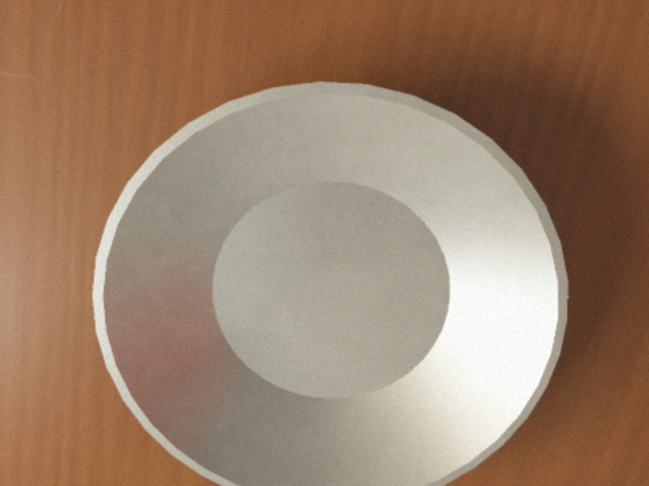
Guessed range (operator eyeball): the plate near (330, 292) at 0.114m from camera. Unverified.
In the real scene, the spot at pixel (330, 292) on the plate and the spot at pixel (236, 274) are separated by 0.032m, point to point.
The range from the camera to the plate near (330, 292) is 0.197m.
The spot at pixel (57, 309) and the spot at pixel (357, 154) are 0.118m apart.
